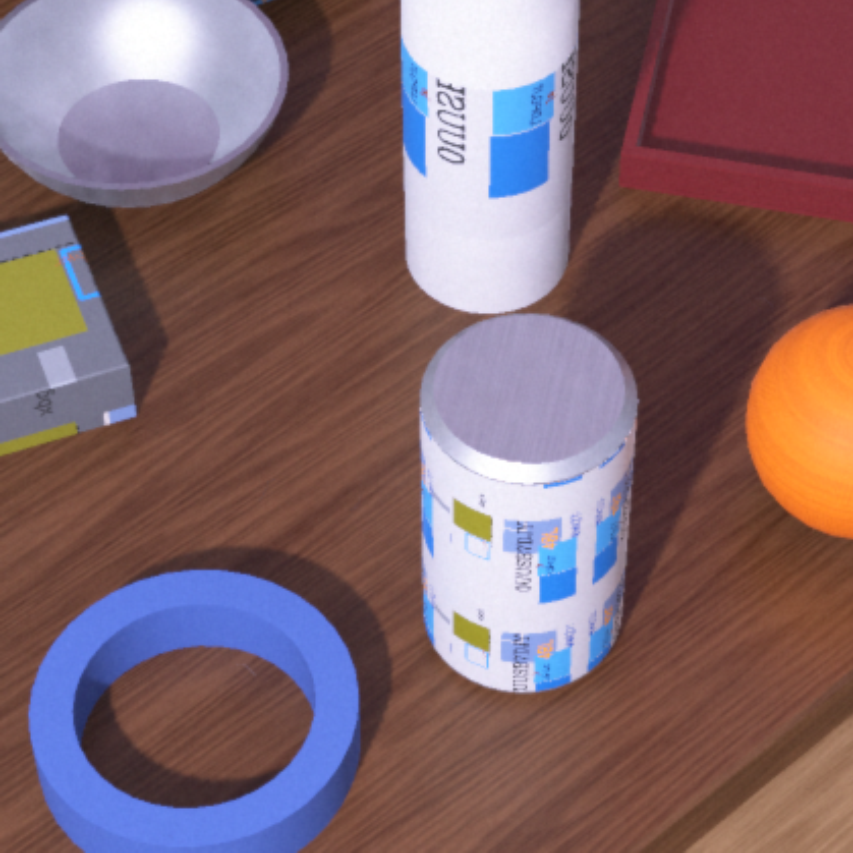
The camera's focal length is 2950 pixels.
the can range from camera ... 880 mm
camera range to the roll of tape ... 959 mm
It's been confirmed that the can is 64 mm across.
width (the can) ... 64 mm
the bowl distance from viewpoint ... 1122 mm
